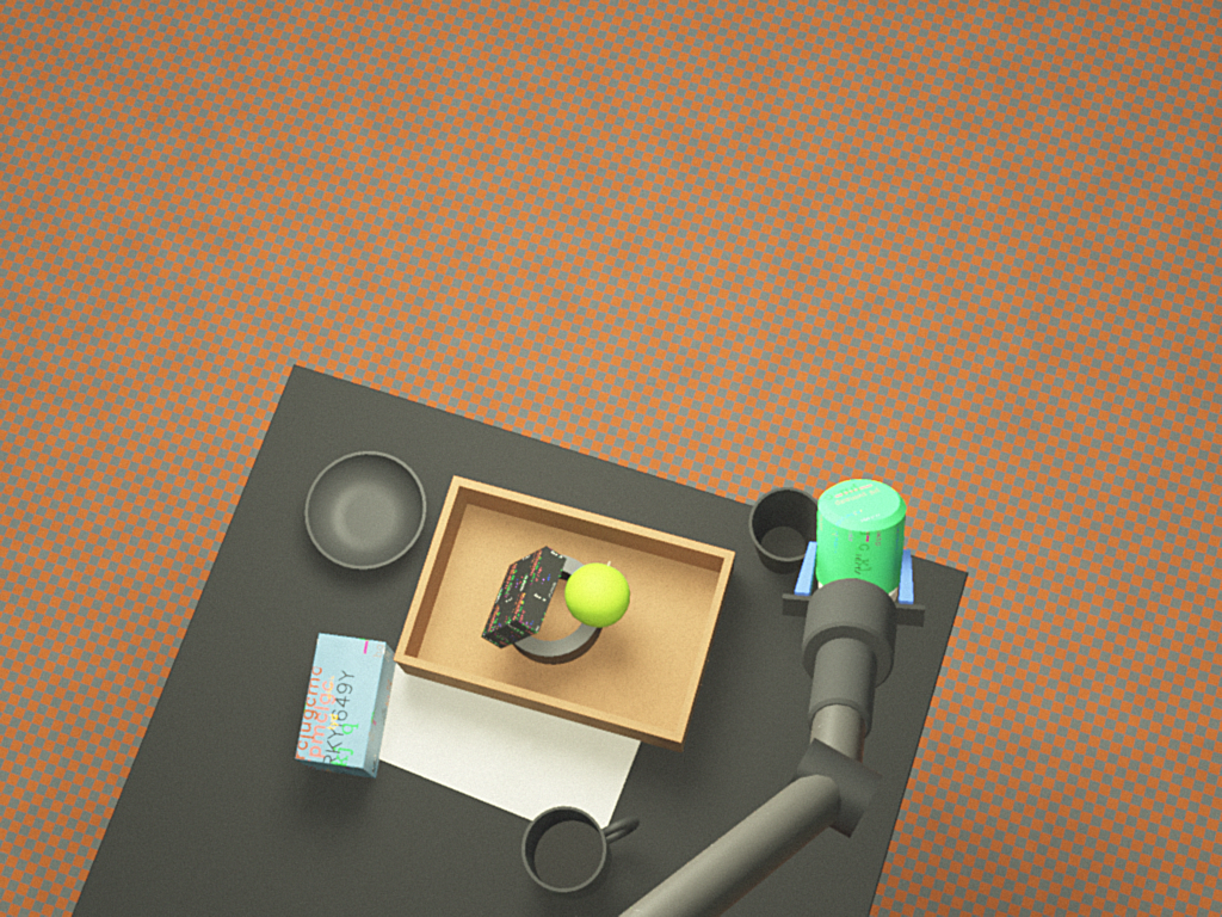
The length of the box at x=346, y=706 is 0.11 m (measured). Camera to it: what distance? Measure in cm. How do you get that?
Physical size = 11.0 cm, as given
Edge pixels: (334, 771), (358, 639)
Size in the image = √((358 − 334)² + (771 − 639)²) = 134 px
Focal length ≈ 1890 px
Distance from the camera = focal length × physical size / size in the image = 1890 × 11.0 / 134 = 155.1 cm
